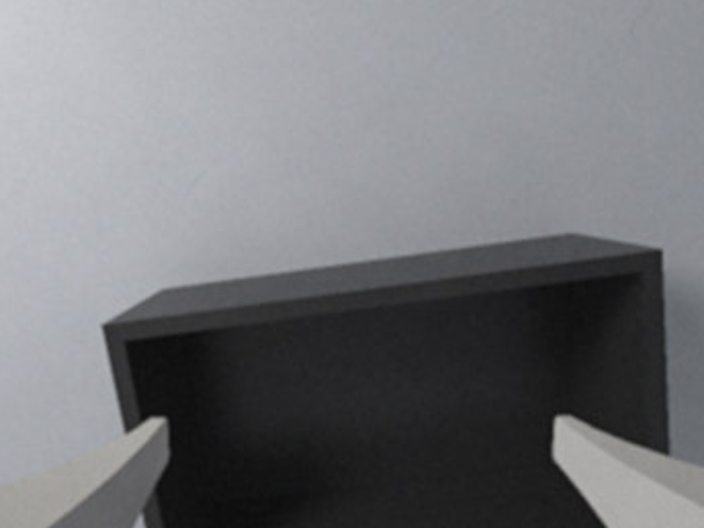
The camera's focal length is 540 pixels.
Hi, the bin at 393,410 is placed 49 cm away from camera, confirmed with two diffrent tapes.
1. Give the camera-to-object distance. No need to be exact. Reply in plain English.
The distance from the camera to the bin at 393,410 is 49 cm.
